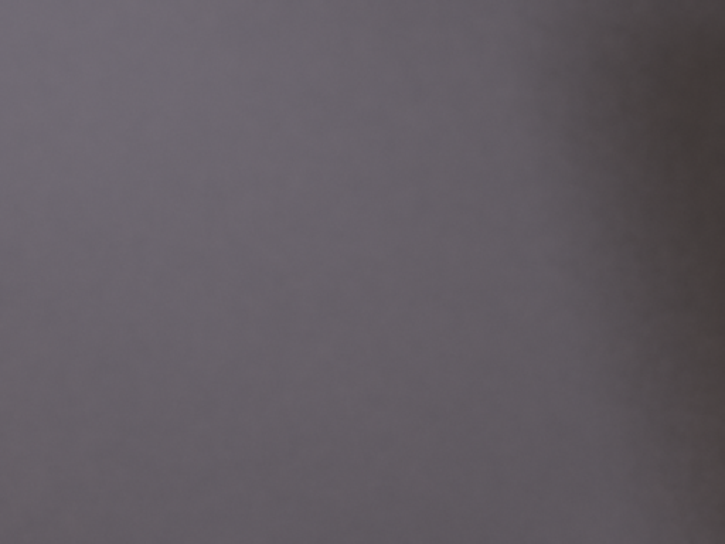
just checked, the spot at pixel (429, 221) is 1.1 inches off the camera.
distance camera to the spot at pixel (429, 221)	1.1 inches
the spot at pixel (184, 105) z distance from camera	1 inch
